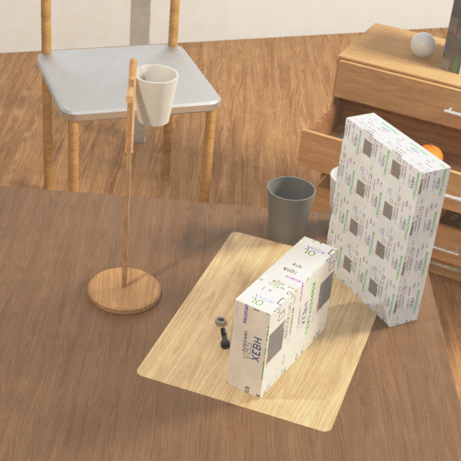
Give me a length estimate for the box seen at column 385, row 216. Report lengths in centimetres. I make the box seen at column 385, row 216 about 30 centimetres.
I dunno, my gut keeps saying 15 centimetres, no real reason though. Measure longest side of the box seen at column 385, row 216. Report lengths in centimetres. It comes to about 30 centimetres.
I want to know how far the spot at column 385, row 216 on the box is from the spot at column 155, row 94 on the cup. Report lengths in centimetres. Looks like 42 centimetres.
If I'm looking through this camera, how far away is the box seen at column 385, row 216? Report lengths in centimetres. The box seen at column 385, row 216 sits about 163 centimetres away.
